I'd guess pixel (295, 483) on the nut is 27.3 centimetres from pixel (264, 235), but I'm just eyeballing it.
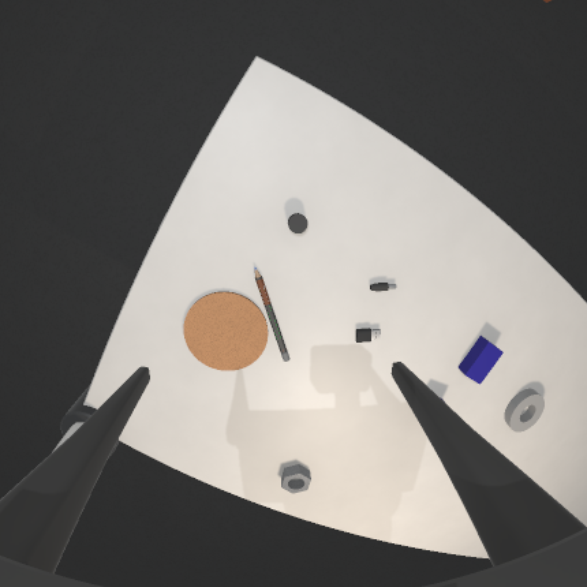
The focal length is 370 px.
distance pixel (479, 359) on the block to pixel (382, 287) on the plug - 17.2 centimetres.
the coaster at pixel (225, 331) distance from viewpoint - 42.9 centimetres.
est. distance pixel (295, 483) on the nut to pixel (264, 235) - 36 centimetres.
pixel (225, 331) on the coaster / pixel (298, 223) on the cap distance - 15.1 centimetres.
